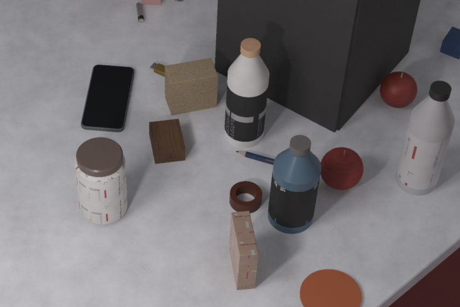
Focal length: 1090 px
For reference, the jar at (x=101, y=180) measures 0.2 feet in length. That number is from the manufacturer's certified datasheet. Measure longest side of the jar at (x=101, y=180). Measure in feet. The answer is 0.2 feet.
